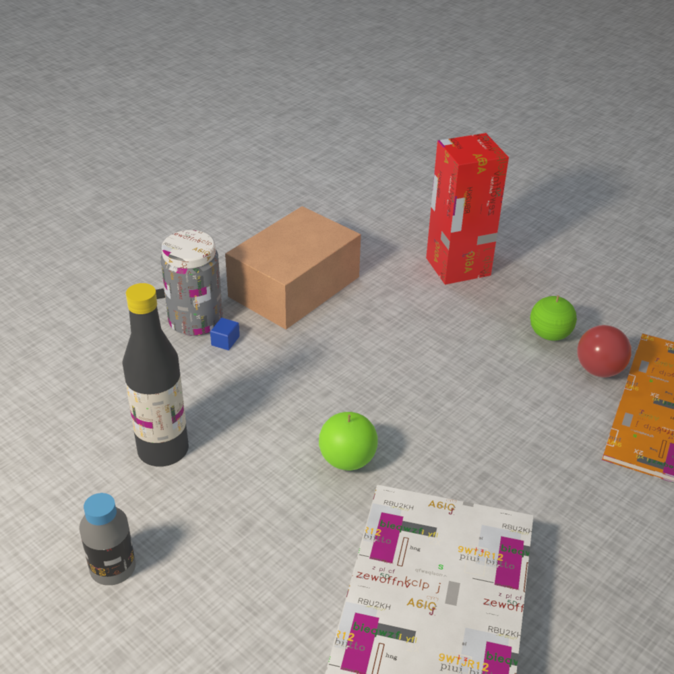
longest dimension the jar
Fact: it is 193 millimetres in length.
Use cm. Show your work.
True size = 19.3 cm (from the question)
No estimate is needed, so the answer is 19.3 cm.
